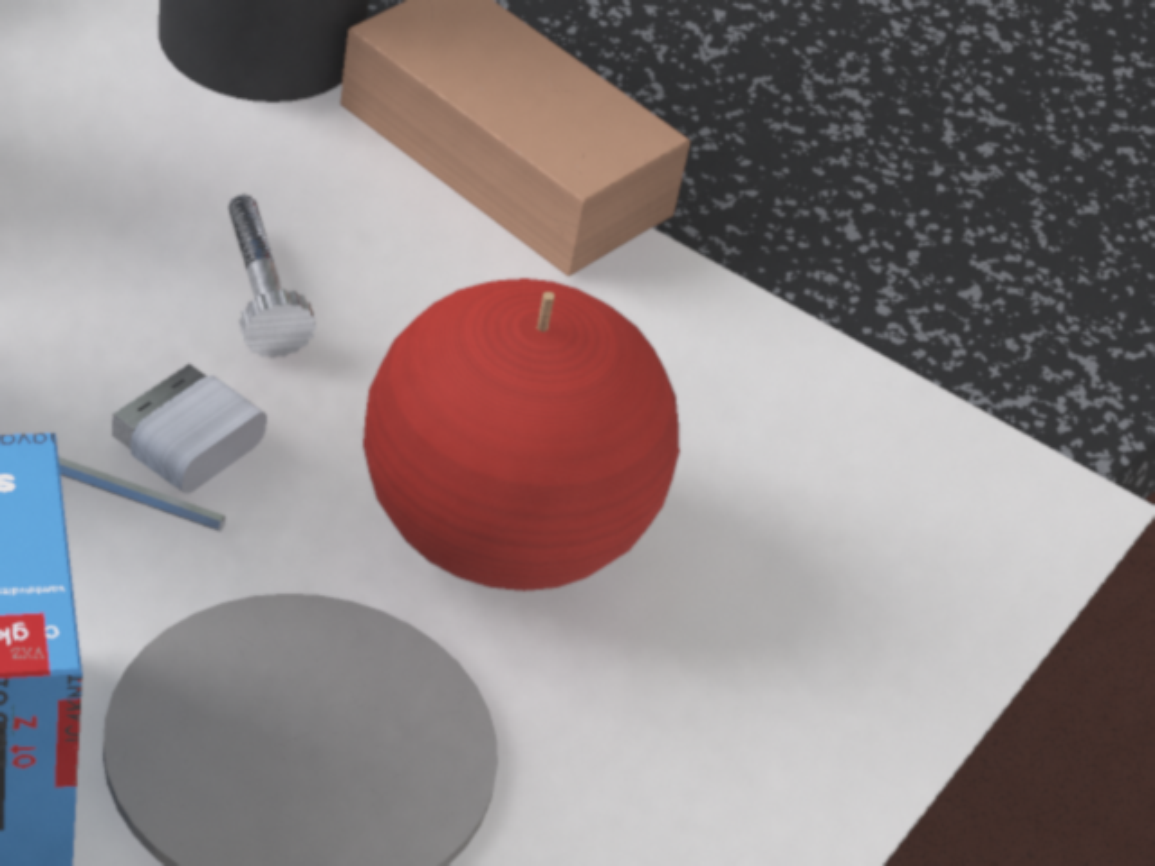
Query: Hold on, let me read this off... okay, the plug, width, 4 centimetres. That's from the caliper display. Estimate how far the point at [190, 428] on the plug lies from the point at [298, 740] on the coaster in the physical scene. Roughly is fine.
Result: 13 centimetres.
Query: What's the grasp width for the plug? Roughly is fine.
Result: 4 centimetres.
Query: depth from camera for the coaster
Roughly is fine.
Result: 89 centimetres.
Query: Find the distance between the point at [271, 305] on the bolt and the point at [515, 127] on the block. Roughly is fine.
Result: 13 centimetres.
